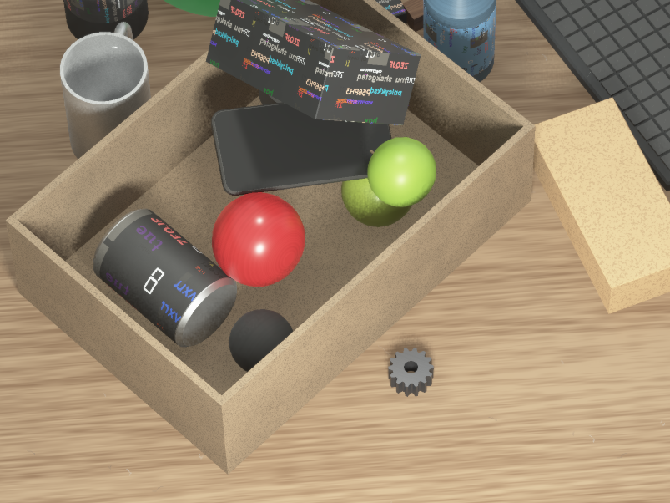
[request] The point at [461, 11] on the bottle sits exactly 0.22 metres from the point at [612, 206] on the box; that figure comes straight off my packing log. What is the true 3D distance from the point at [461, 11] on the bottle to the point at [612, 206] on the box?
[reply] 0.22 metres
